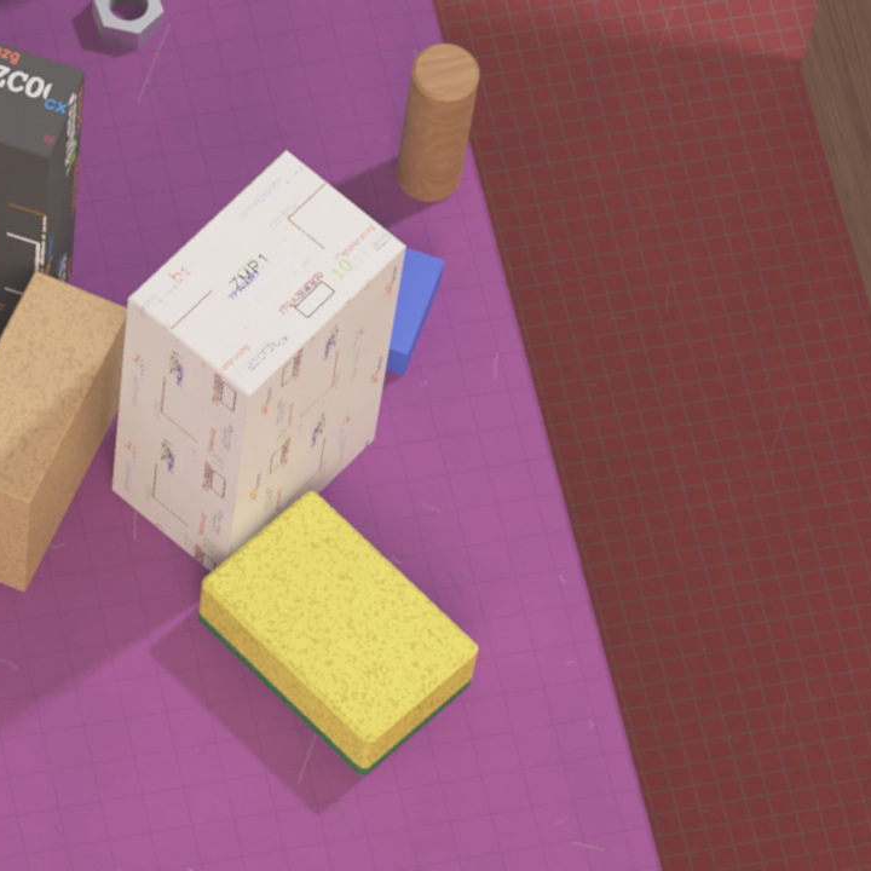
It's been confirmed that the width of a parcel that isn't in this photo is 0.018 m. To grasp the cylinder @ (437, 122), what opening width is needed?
About 0.03 m

